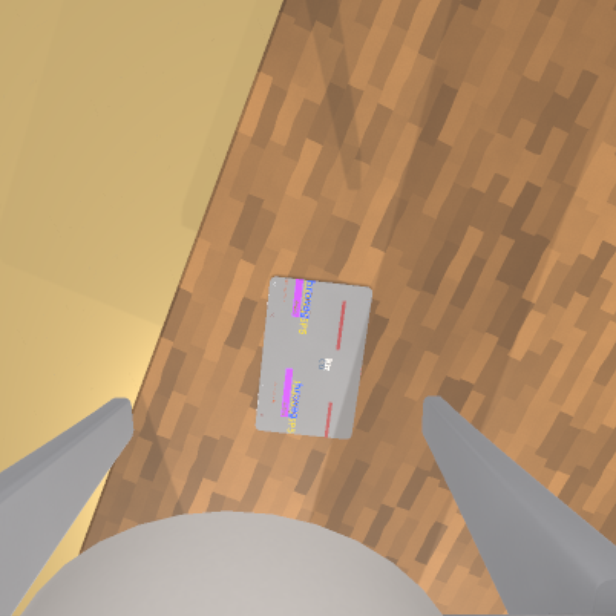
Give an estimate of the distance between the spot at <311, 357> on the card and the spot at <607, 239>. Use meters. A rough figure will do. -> 0.16 metres
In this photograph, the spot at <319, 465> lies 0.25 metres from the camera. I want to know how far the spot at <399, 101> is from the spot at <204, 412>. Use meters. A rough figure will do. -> 0.19 metres
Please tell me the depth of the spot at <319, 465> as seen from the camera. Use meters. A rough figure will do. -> 0.25 metres
